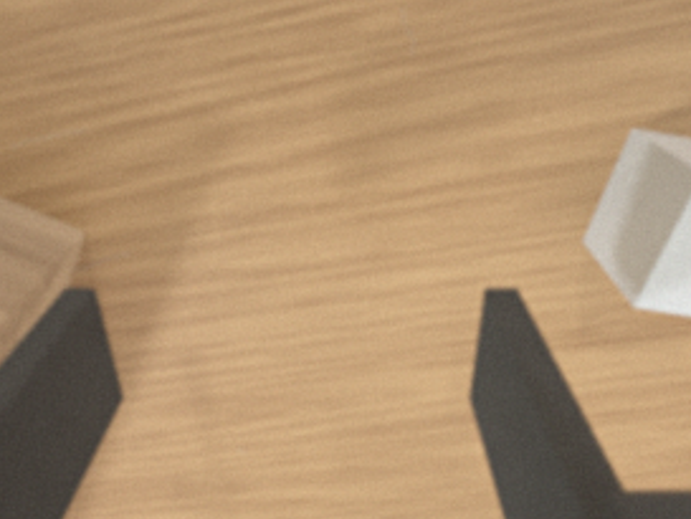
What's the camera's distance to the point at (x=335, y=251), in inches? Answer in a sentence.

The depth of the point at (x=335, y=251) is 5.1 in.

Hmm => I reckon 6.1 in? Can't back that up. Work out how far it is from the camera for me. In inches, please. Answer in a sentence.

Measured from the camera, the point at (x=335, y=251) is 5.1 in away.

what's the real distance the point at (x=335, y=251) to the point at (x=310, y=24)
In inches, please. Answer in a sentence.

Between the point at (x=335, y=251) and the point at (x=310, y=24), the distance is 2 in.

